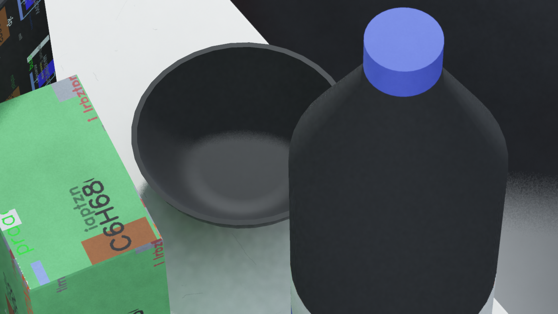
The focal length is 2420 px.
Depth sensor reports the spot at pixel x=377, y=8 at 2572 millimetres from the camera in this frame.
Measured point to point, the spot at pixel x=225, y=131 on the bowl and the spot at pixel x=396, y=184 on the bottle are 375 millimetres apart.
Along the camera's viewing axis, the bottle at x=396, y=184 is 1039 millimetres out.
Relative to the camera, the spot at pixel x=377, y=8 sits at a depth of 2572 millimetres.
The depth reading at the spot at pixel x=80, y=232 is 1137 millimetres.
